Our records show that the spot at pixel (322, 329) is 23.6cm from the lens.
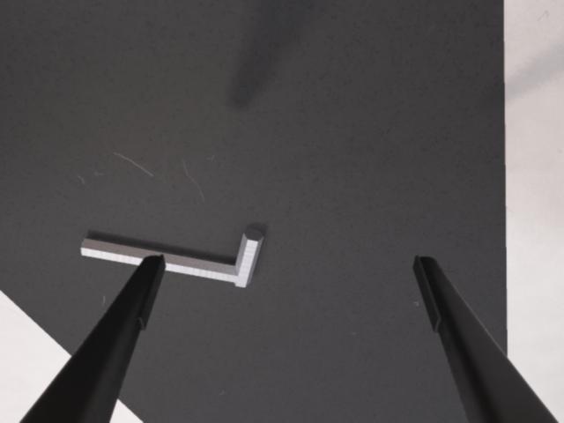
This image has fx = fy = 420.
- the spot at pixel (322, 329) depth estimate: 23.6cm
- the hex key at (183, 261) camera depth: 19.7cm
